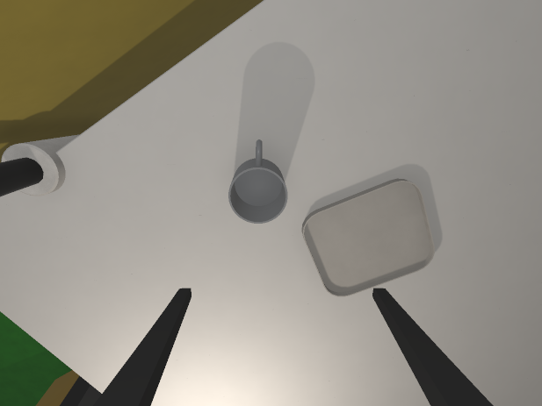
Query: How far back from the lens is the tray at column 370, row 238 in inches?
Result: About 20.8 inches.
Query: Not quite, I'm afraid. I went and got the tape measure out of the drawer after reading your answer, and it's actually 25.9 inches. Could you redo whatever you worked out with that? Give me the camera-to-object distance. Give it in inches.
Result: 25.9 inches.
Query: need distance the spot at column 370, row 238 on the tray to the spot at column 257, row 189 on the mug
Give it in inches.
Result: About 11.9 inches.
